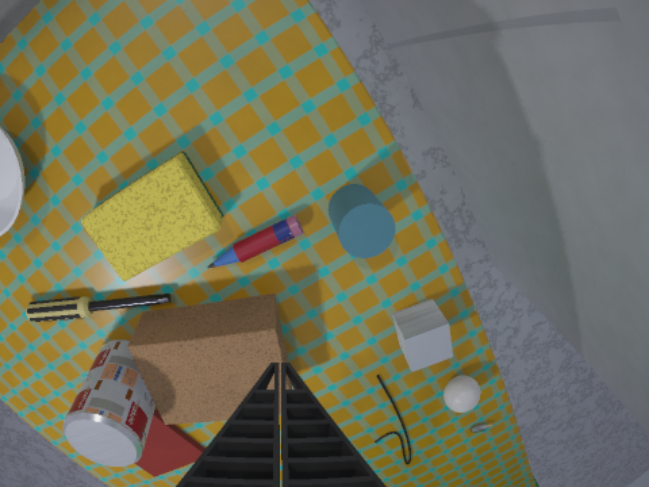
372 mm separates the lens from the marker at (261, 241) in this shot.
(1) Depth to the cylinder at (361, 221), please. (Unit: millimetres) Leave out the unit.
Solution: 331
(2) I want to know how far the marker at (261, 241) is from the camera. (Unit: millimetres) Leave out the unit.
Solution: 372
